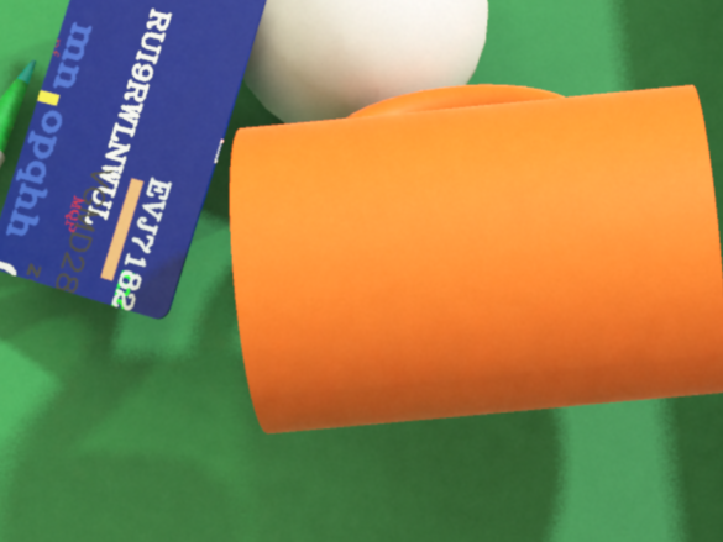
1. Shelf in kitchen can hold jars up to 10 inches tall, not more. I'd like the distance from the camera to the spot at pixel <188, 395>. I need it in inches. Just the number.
22
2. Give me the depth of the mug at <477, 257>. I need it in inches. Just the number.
17.7
